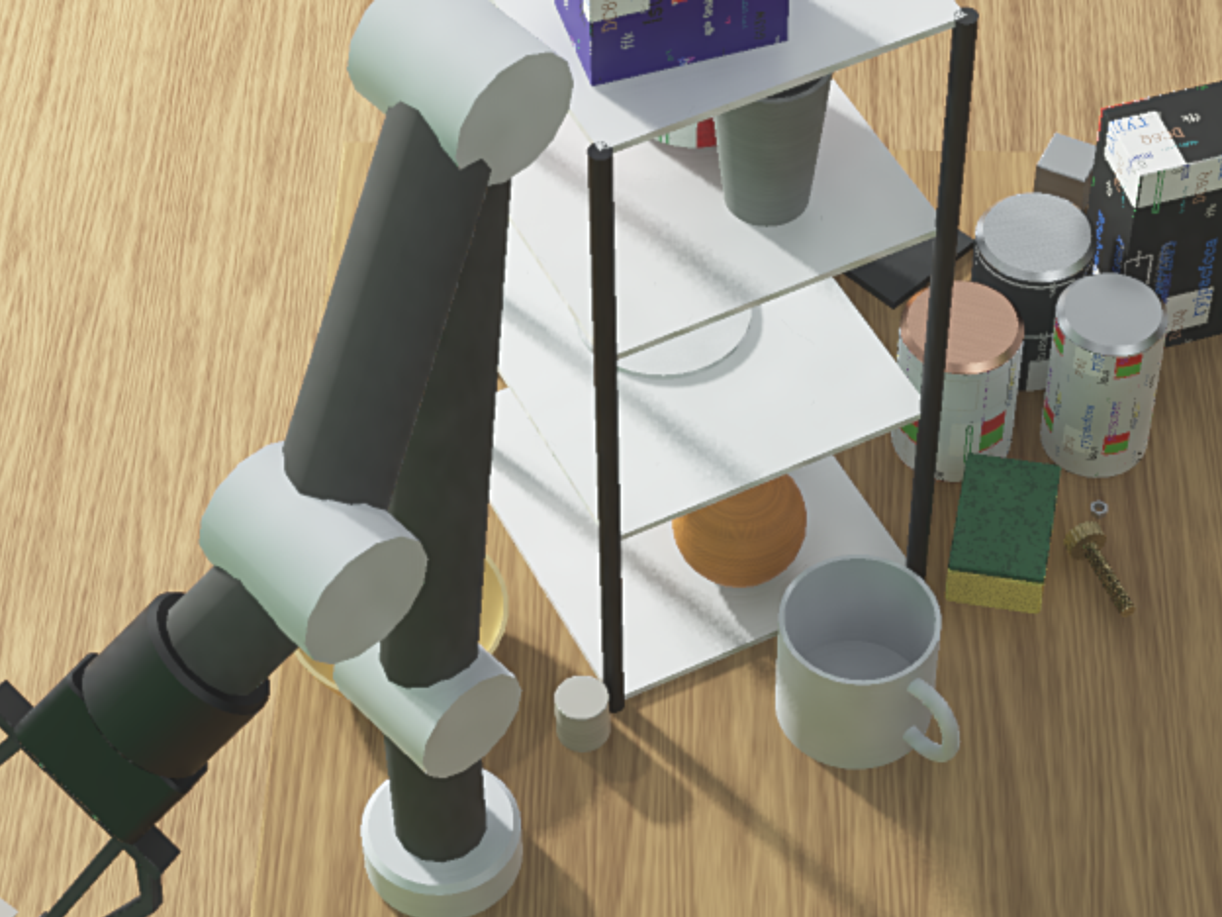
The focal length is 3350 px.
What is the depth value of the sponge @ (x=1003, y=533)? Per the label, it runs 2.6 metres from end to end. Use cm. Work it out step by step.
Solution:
2.6 metres can't be right, so I'll go by the picture.
Physical span ≈ 9.4 cm
Endpoints: (991, 607), (1013, 460)
Span in pixels = sqrt((1013 - 991)^2 + (607 - 460)^2) = 149 px
Distance = focal length * physical span / span in pixels = 3350 * 9.4 / 149 = 211.3 cm
